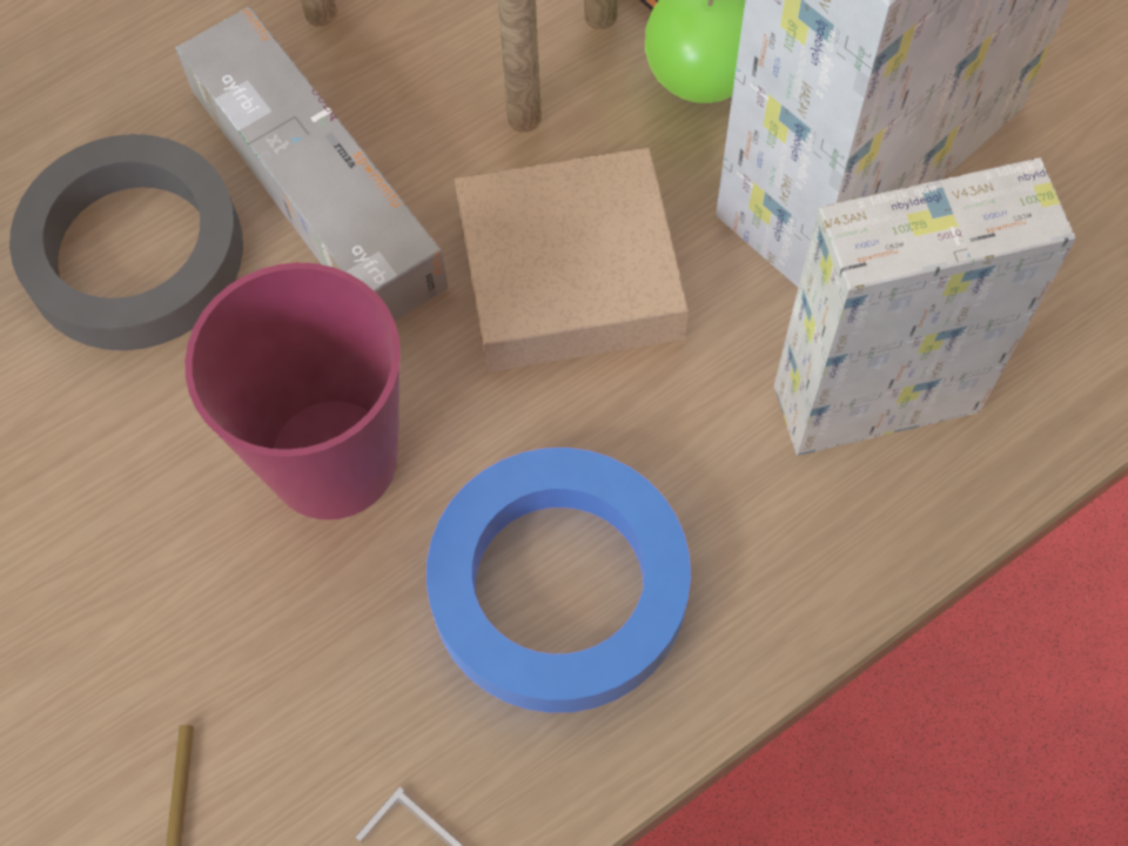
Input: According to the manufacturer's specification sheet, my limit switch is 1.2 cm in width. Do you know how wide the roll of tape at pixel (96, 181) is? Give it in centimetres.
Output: The roll of tape at pixel (96, 181) measures 10.6 cm across.
